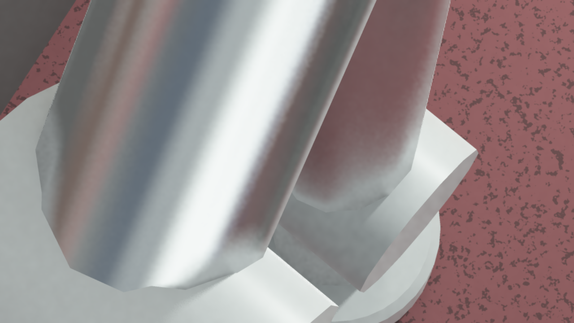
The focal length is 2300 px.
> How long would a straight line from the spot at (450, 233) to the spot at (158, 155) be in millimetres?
The distance is about 580 millimeters.
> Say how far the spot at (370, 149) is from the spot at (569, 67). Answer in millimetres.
They're about 312 millimeters apart.
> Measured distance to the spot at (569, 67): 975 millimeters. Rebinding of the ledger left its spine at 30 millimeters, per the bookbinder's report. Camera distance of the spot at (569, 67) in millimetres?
975 millimeters from the camera.
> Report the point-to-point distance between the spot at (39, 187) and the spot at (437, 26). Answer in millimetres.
It comes to 195 millimeters.
